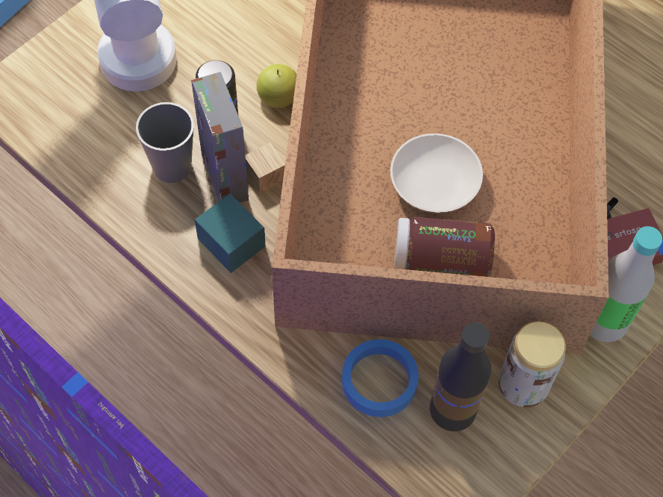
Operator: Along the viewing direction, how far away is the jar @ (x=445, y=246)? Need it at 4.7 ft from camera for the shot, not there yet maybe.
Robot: The scene depth at the jar @ (x=445, y=246) is 5.1 ft.
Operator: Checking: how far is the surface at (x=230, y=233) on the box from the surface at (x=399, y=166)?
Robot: Measured in 3D, the distance from the surface at (x=230, y=233) on the box to the surface at (x=399, y=166) is 0.9 ft.
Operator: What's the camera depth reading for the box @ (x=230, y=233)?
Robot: Relative to the camera, the box @ (x=230, y=233) sits at a depth of 5.2 ft.
